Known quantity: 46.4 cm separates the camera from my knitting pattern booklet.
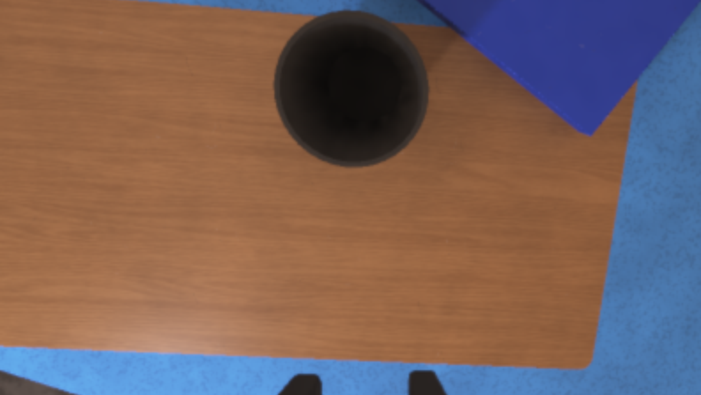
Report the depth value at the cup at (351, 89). 39.8 cm.
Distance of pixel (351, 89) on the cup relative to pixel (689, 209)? 27.2 cm.
